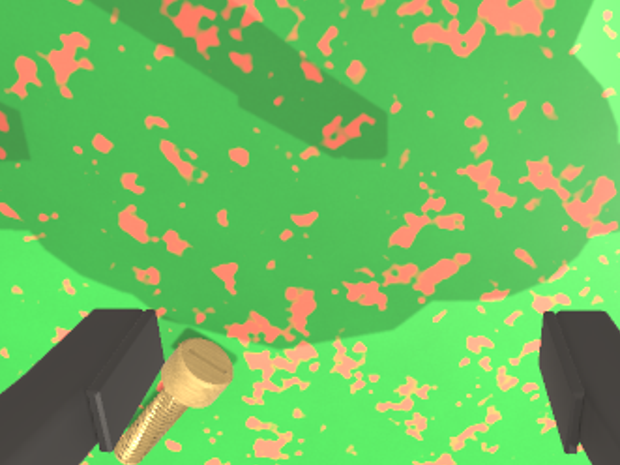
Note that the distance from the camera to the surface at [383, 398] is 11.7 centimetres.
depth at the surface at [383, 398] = 11.7 centimetres
